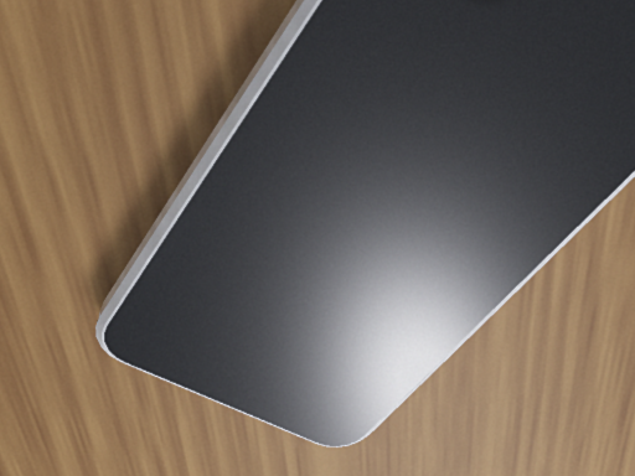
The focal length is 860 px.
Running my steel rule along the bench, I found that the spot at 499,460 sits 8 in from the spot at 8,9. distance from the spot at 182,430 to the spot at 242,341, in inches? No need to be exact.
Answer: I get 2 in.
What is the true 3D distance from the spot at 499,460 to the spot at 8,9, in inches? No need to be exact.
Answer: It comes to 8 in.
